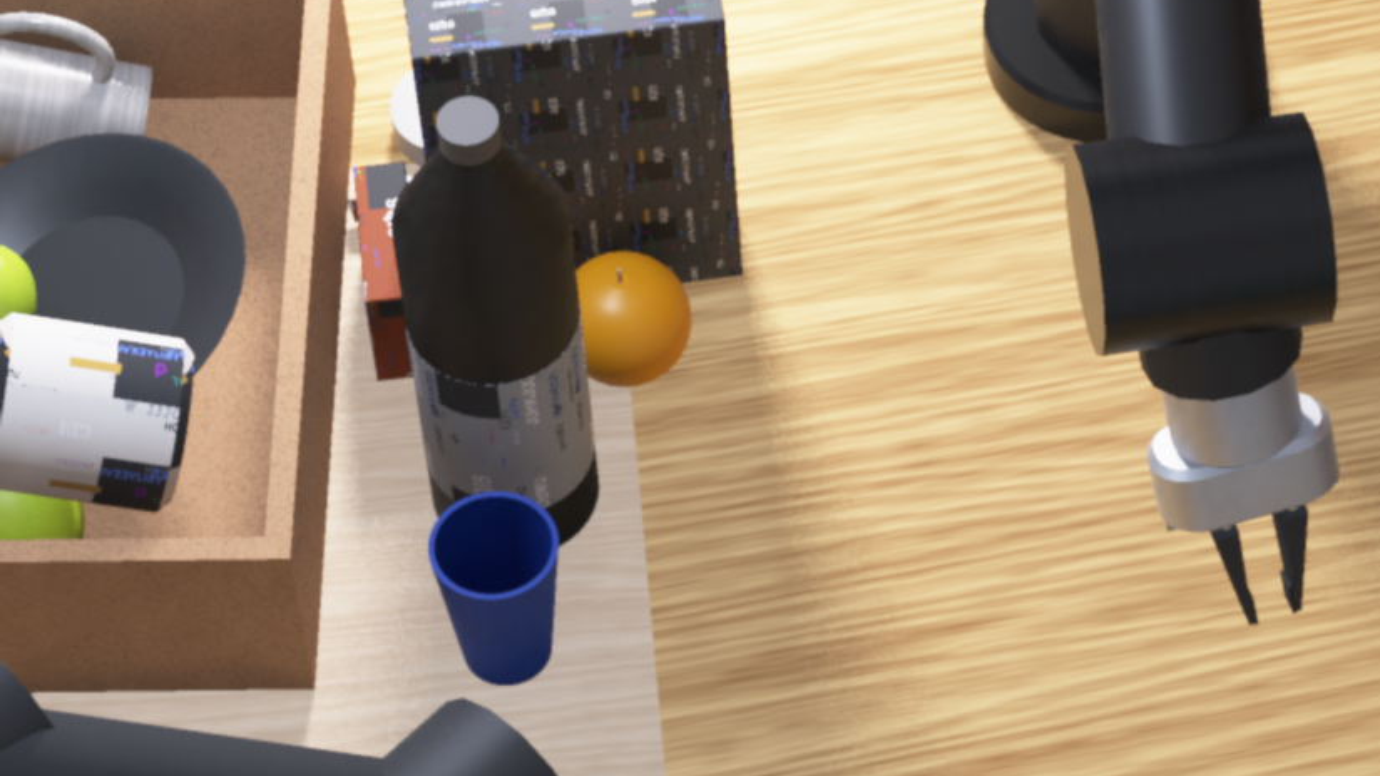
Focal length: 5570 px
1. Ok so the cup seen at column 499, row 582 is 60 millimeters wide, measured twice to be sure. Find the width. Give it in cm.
6 cm
